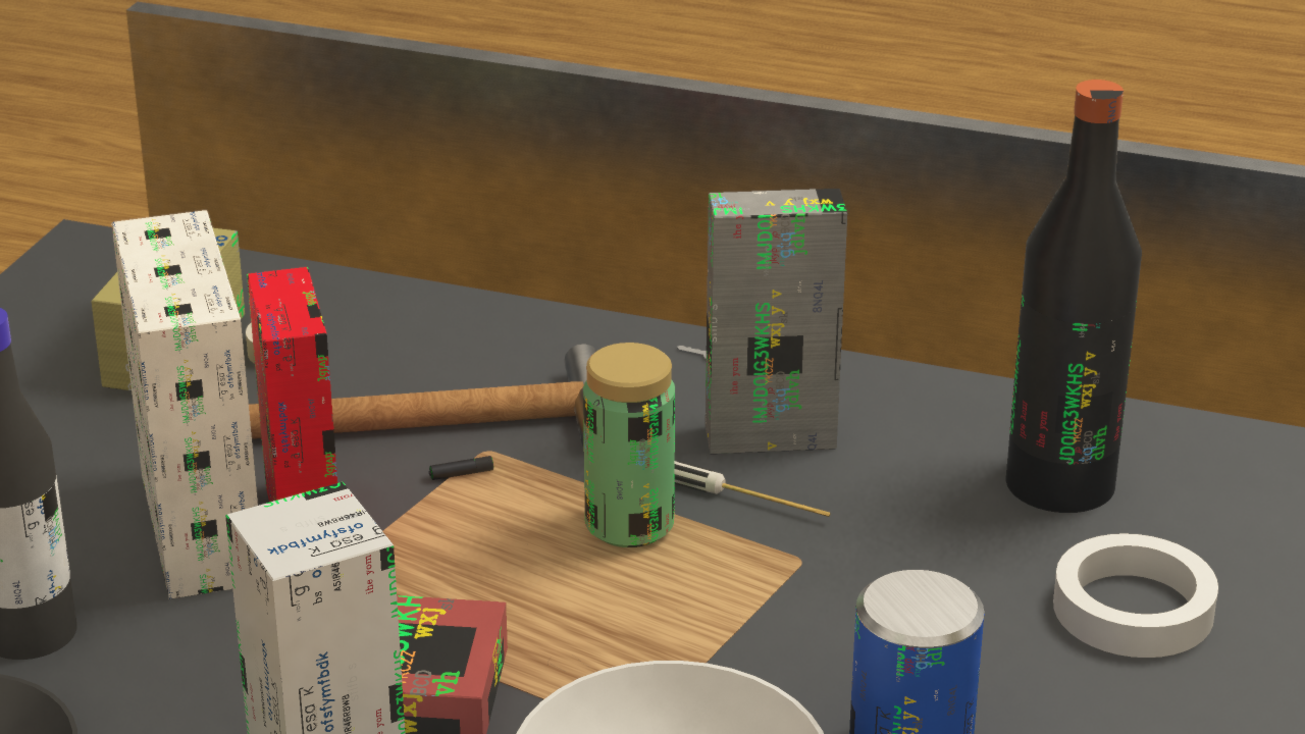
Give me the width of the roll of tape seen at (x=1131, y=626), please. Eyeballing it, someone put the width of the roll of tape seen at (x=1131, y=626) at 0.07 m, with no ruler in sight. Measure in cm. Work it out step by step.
Distance ≈ 163.4 cm
Opposite edges: (1055, 584), (1215, 607)
Size in the image = √((1215 − 1055)² + (607 − 584)²) = 162 px
Focal length ≈ 2560 px
Real size = distance × size in the image / focal length = 163.4 × 162 / 2560 = 10.3 cm
